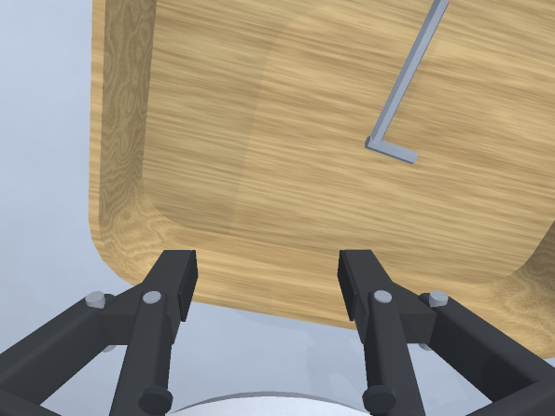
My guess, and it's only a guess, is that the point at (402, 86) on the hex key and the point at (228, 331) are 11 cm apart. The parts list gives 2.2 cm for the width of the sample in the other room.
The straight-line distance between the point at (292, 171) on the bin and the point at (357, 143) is 3 cm.
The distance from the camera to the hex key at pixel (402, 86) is 16 cm.
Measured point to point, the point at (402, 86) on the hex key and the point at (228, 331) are 17 cm apart.
